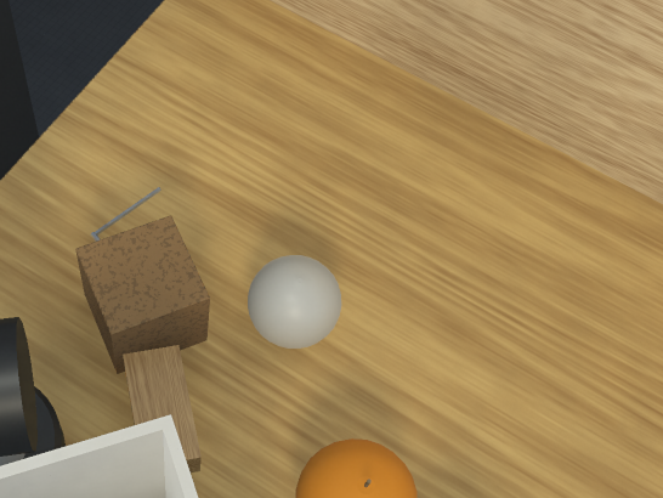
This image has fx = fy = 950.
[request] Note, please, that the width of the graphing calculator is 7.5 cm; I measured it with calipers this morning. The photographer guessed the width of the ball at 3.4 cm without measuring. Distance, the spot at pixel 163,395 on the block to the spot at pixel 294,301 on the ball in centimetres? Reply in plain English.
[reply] About 10.9 cm, straight-line.
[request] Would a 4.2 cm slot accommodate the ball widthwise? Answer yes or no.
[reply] No.
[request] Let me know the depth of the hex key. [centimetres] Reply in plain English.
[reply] Somewhere near 73.9 cm.
